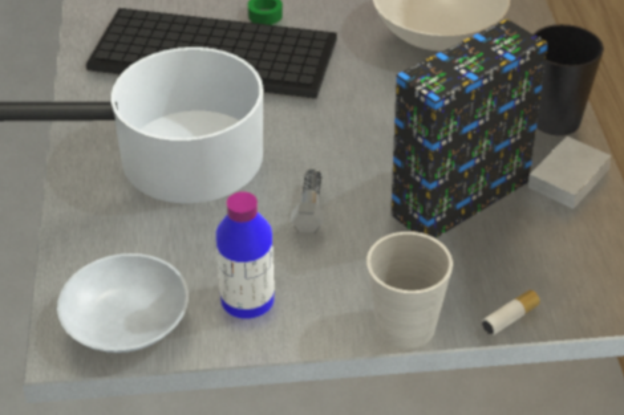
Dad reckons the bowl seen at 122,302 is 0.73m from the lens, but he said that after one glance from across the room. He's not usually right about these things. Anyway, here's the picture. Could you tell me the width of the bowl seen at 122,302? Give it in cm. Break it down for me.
Distance from the camera ≈ 128.5 cm
Endpoints: (59, 302), (187, 302)
Span in pixels = 187 − 59 = 128 px
Focal length ≈ 1280 px
Actual span = distance from the camera × span in pixels ÷ focal length = 128.5 × 128 ÷ 1280 = 12.8 cm
